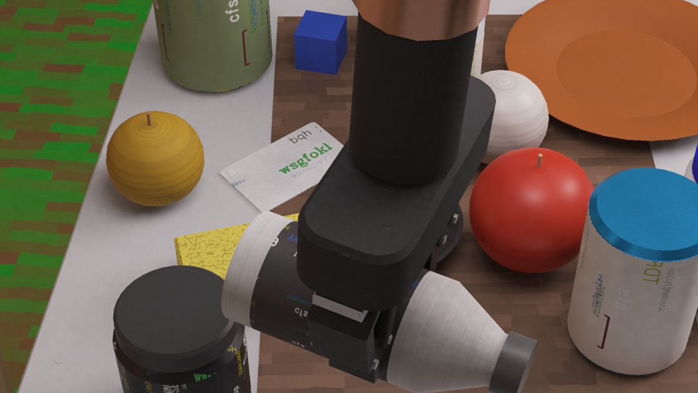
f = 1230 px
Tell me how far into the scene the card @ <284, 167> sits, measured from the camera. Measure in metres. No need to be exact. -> approximately 0.88 m
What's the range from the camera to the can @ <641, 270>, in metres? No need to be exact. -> approximately 0.67 m
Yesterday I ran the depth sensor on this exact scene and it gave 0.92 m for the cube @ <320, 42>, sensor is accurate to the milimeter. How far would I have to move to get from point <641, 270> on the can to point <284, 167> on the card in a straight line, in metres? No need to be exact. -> approximately 0.29 m
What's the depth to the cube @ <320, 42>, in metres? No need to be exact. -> 0.92 m
